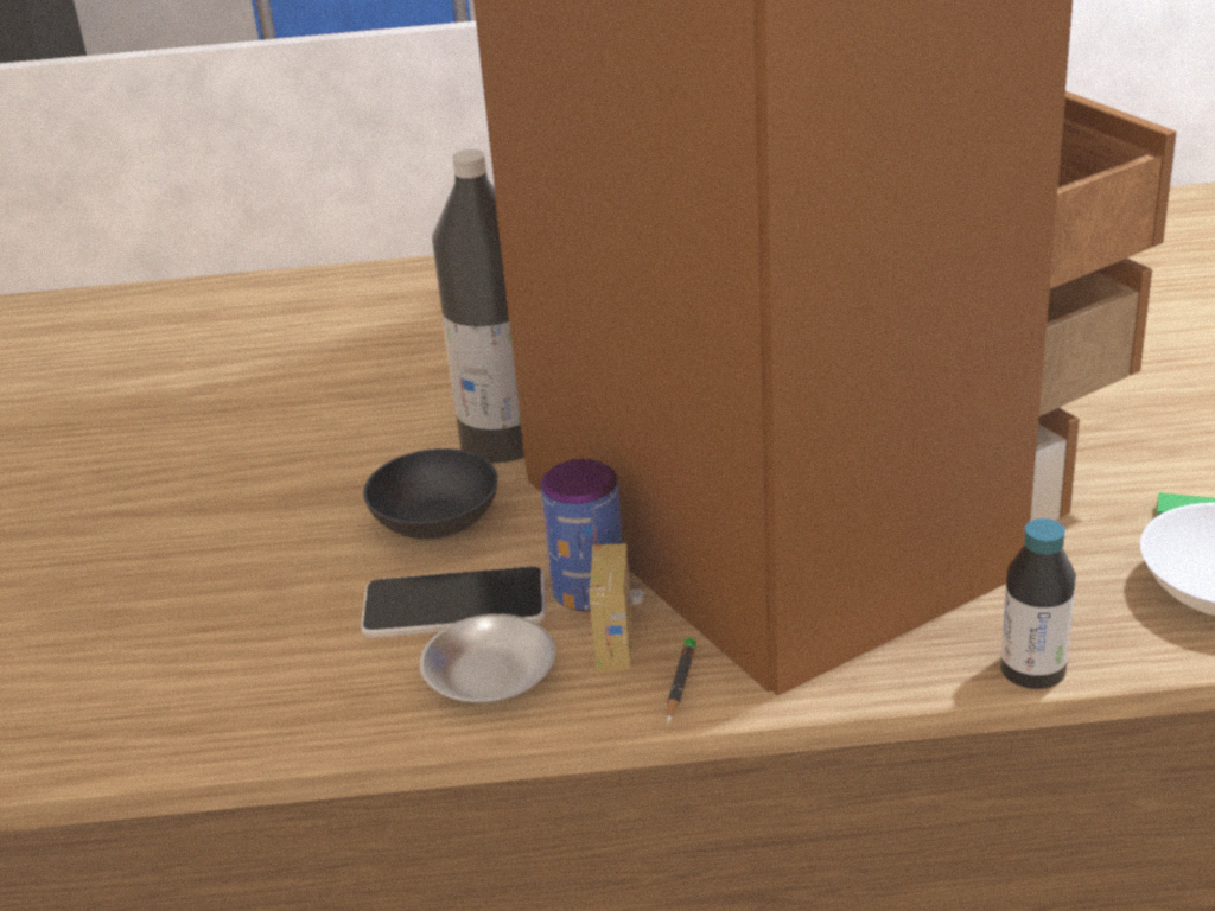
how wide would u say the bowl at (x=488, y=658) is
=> 0.11 metres
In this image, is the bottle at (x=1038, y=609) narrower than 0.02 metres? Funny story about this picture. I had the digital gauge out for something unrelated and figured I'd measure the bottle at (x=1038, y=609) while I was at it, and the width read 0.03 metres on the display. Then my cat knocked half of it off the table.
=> no
